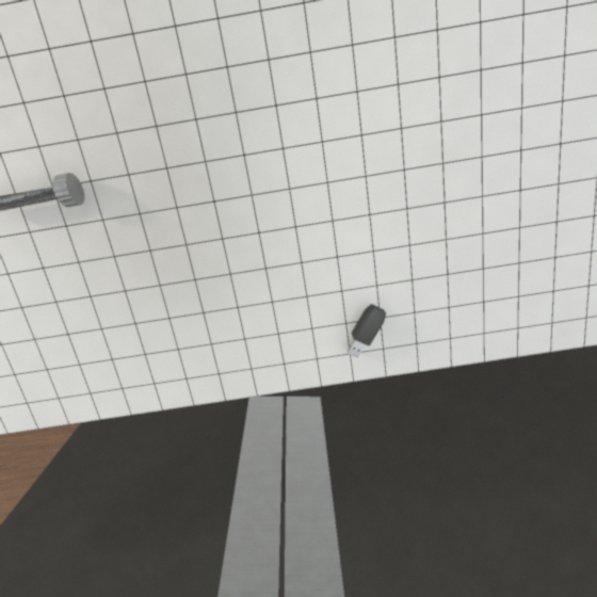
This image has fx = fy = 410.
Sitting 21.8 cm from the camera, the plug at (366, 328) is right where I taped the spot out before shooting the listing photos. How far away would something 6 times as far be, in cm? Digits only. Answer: 130.8
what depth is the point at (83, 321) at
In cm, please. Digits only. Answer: 22.3
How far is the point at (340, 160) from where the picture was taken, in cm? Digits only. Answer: 19.9
